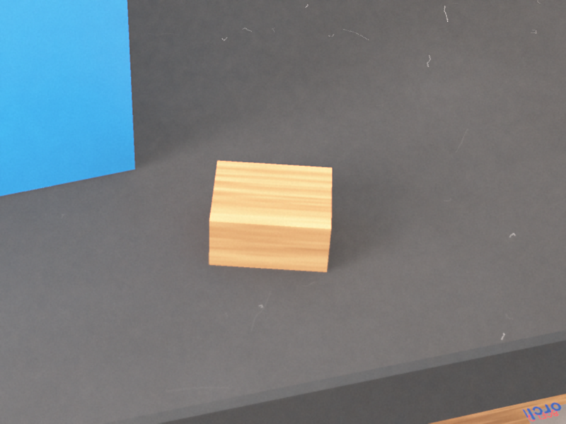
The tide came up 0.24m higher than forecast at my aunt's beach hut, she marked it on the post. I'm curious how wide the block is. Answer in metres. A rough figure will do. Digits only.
0.03
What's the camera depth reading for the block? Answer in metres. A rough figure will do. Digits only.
0.33
